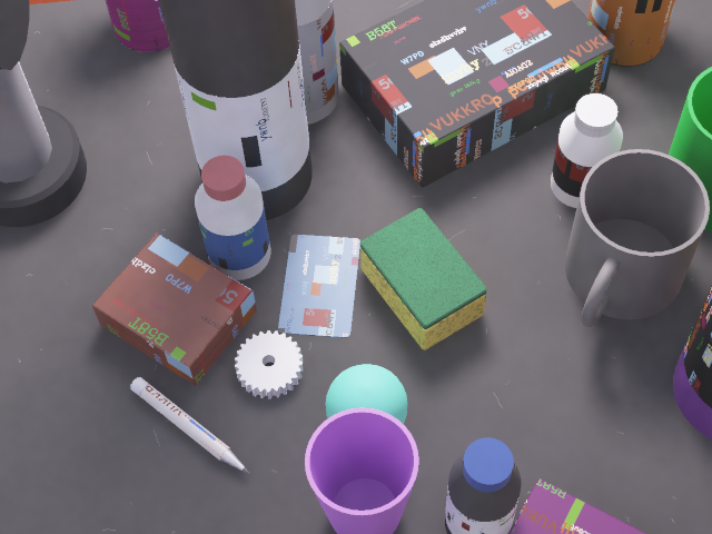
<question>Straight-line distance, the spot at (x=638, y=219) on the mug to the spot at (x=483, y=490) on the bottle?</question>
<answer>~30.2 cm</answer>
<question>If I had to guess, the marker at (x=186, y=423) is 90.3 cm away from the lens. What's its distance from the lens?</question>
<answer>~87.6 cm</answer>
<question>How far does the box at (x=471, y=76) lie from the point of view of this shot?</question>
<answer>~97 cm</answer>
